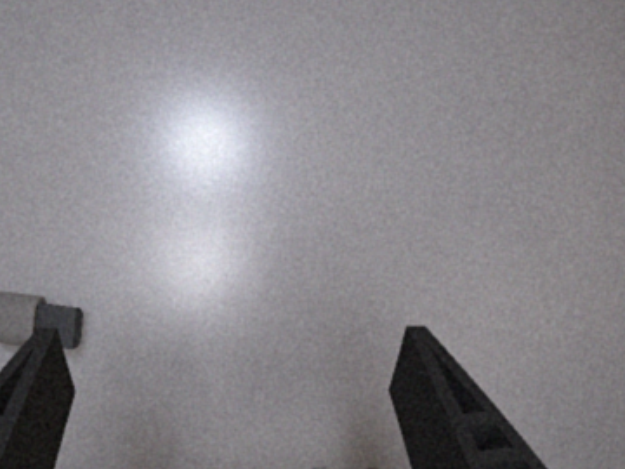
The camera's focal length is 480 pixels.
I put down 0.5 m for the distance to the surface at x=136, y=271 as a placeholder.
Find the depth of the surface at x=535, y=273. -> 0.211 m
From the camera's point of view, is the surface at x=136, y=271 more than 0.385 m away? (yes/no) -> No
